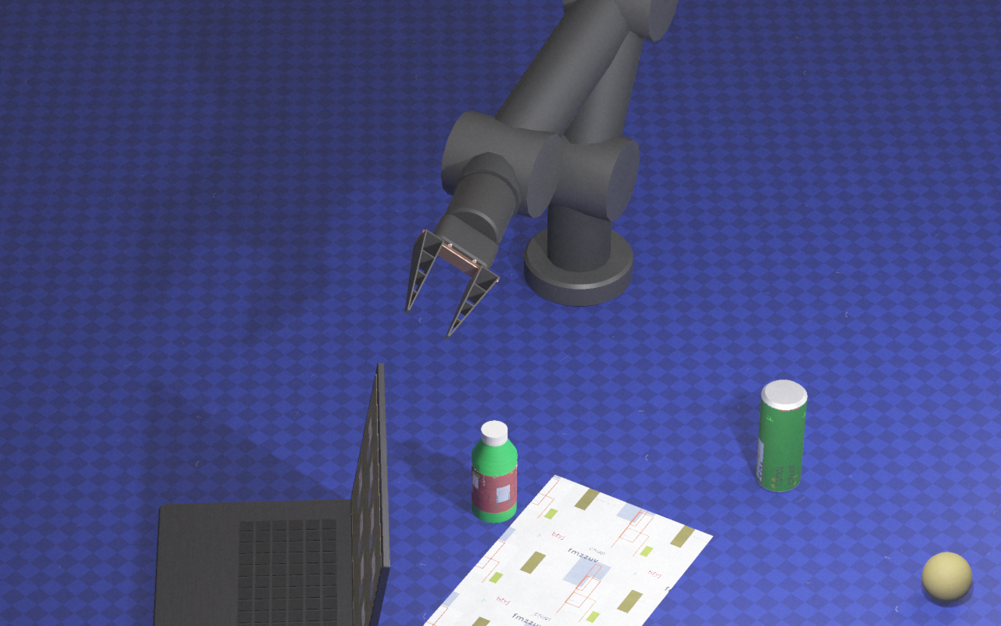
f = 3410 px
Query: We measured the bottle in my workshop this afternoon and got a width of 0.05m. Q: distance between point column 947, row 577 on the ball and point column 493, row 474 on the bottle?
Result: About 0.52m.
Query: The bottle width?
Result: 0.05m.
